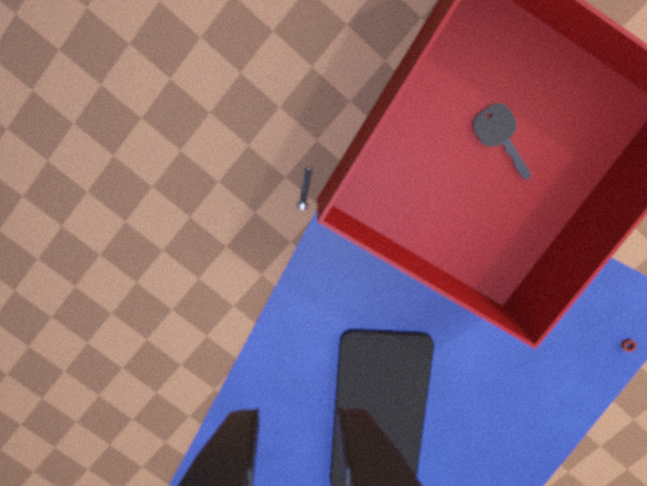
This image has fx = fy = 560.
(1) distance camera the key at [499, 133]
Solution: Maybe 398 millimeters.
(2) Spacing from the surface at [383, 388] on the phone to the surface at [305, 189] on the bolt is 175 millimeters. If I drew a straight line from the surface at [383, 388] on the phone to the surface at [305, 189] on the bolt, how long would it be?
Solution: No need to estimate: it's 175 millimeters.
